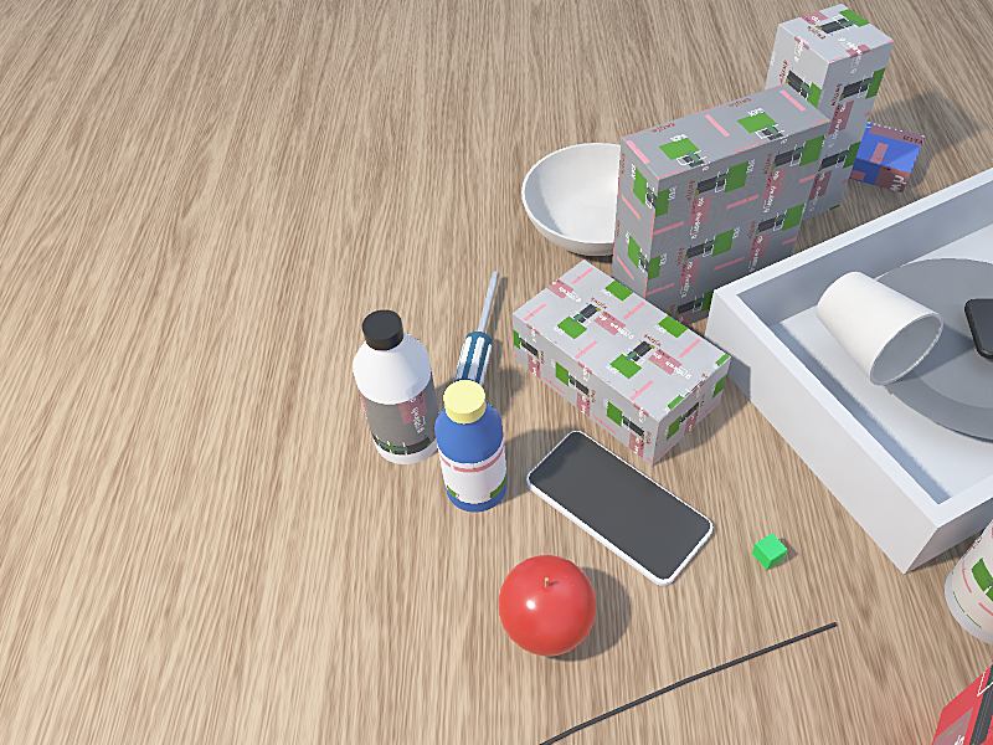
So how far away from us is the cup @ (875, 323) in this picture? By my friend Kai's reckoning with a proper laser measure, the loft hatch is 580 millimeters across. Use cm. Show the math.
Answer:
Real size ~ 10.1 cm
Opposite edges: (837, 279), (919, 362)
Size in pixels = sqrt((919 - 837)**2 + (362 - 279)**2) = 117 px
Focal length ~ 870 px
Distance = focal length * real size / size in pixels = 870 * 10.1 / 117 = 75.1 cm
